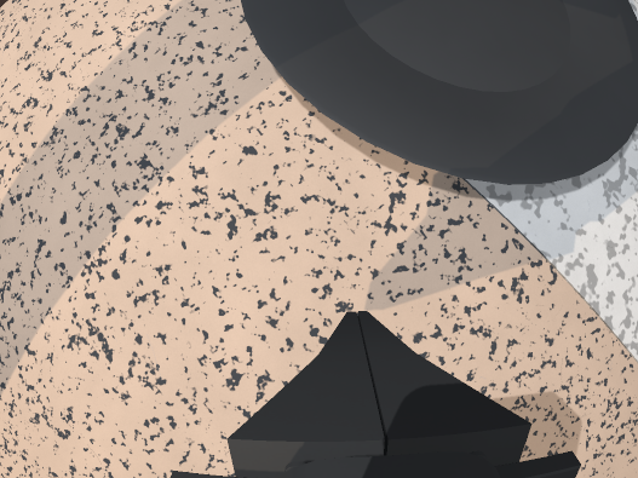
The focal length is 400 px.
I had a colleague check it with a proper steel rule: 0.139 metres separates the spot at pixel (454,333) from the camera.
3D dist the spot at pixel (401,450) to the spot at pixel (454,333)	0.091 metres
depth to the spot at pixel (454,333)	0.139 metres
